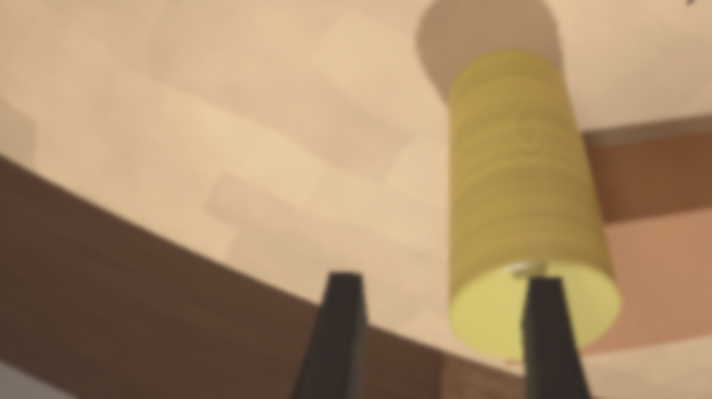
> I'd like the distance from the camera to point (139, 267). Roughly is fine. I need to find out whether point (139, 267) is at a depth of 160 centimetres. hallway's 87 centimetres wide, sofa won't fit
about 135 centimetres
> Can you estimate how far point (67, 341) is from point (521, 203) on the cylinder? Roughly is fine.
about 186 centimetres
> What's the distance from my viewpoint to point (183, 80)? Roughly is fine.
about 21 centimetres
